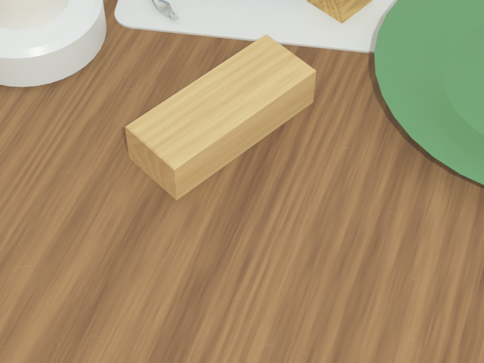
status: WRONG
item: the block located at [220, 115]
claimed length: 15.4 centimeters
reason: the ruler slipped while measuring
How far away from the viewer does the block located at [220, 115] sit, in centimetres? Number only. 60.2
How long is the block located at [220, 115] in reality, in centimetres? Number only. 12.5
